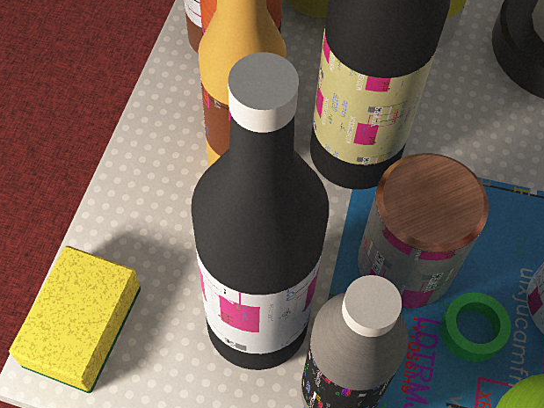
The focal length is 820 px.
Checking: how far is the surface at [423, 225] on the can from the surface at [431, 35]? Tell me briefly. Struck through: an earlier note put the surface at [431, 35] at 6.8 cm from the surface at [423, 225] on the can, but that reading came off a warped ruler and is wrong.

approx 11.9 cm

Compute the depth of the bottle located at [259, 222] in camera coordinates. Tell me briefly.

Depth: 41 cm.

